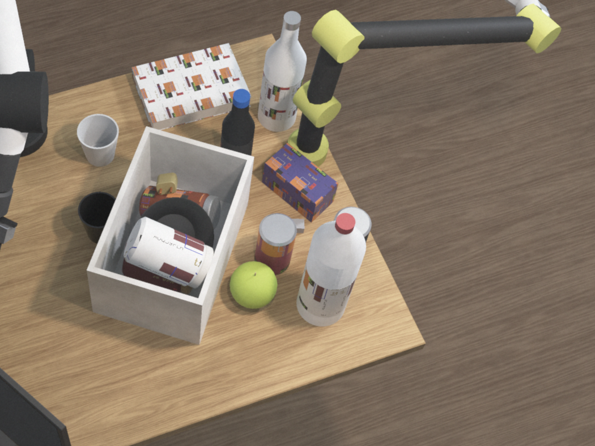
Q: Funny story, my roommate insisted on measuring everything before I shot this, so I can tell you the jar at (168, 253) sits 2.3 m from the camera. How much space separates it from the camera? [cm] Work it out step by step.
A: Depth = 230.0 cm (as stated)
Answer: 230.0 cm
